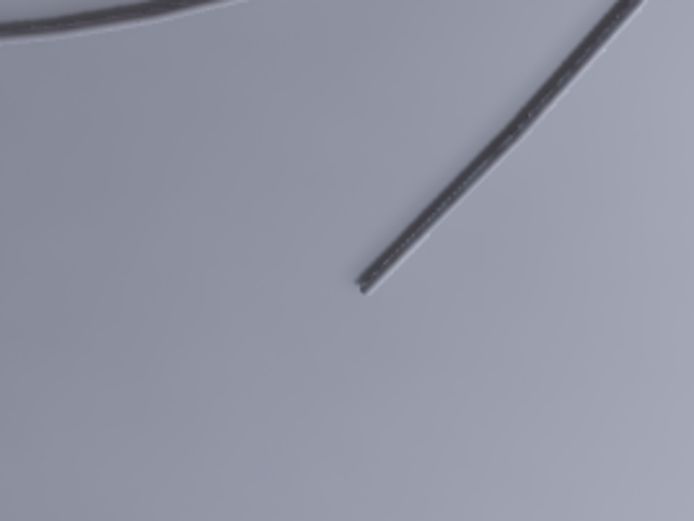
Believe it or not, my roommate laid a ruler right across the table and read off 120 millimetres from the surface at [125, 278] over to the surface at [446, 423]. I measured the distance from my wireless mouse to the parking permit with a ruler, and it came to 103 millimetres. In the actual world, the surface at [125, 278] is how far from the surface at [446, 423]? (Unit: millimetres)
120 millimetres
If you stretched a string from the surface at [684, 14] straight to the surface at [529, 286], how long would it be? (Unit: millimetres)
About 93 millimetres
